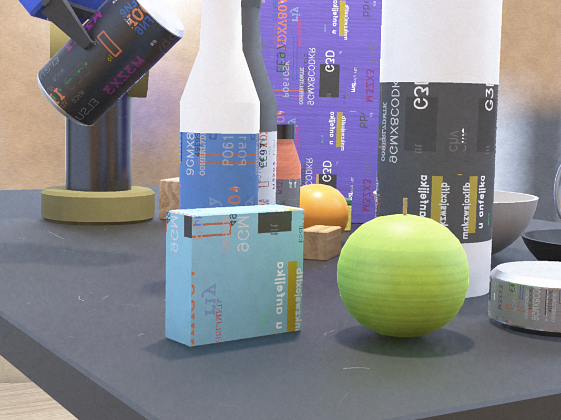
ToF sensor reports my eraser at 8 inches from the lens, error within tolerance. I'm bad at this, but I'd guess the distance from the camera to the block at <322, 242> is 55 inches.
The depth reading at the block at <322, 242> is 35 inches.
